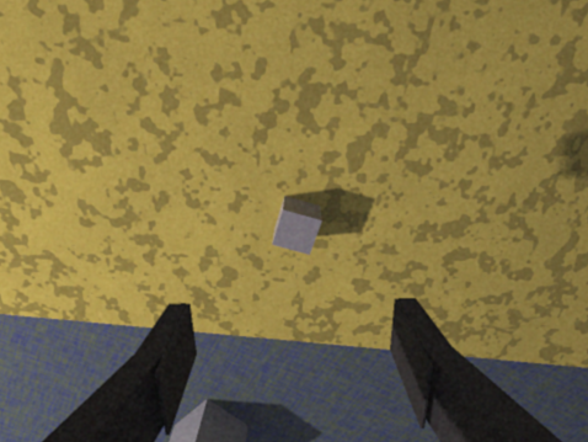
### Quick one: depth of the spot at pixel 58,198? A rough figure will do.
23 cm

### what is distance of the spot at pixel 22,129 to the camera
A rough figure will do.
22 cm

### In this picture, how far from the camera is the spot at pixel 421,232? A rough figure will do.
24 cm

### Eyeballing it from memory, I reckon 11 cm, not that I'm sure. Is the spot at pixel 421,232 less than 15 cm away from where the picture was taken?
No

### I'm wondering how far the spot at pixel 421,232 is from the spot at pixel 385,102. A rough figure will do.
9 cm

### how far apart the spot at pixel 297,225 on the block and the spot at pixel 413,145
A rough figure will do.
8 cm

